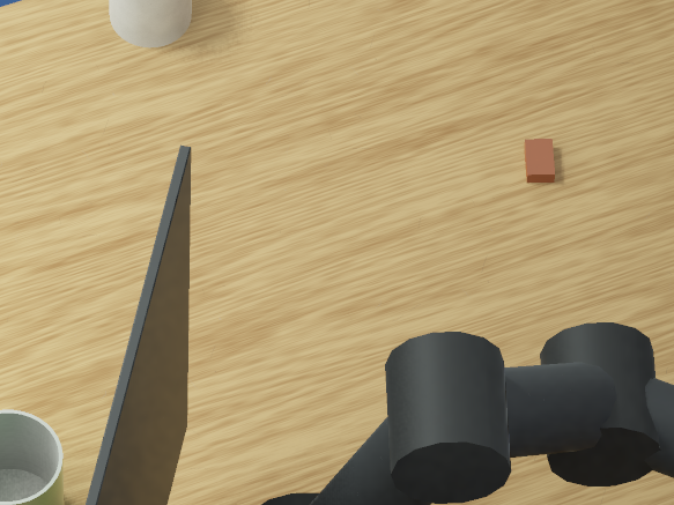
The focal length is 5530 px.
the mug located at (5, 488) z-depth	4.34 meters
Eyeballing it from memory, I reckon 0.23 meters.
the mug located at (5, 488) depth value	4.34 meters
